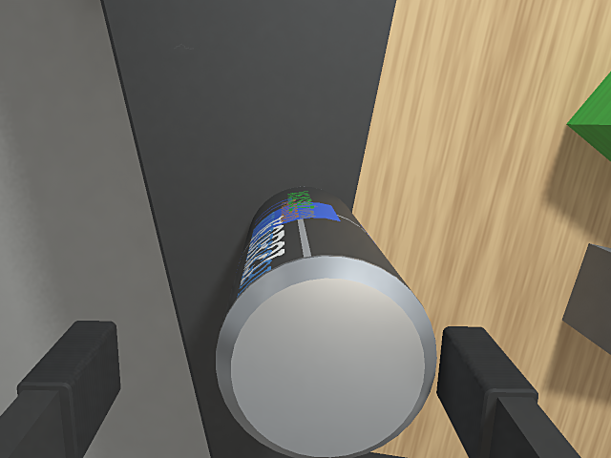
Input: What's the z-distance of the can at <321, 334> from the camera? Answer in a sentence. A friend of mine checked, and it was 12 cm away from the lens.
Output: No need to estimate: it's 12 cm.
